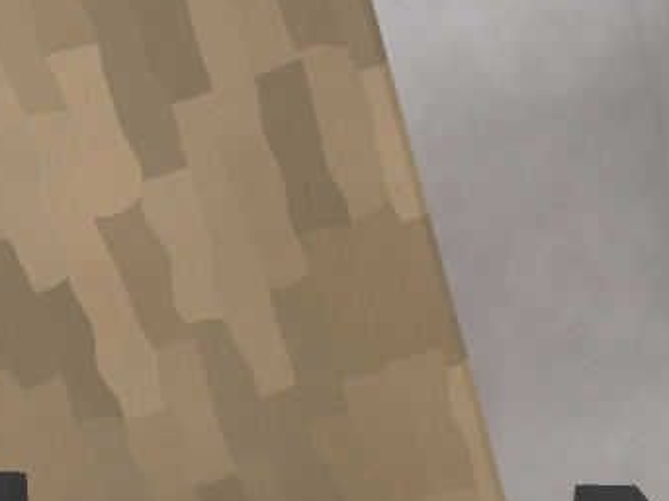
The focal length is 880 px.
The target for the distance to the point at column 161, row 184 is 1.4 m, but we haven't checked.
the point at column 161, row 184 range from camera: 0.174 m.
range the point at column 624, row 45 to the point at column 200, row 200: 0.949 m.
